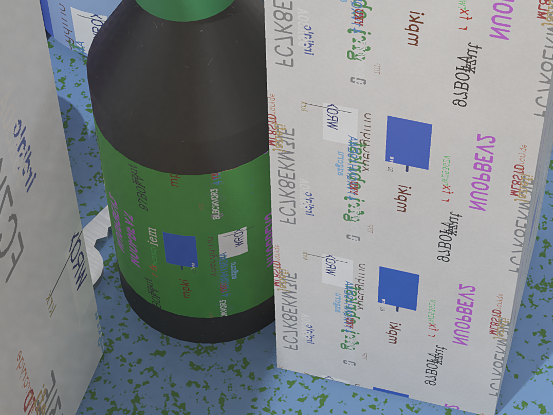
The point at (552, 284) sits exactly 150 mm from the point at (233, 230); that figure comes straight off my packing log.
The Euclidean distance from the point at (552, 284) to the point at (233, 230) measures 150 mm.
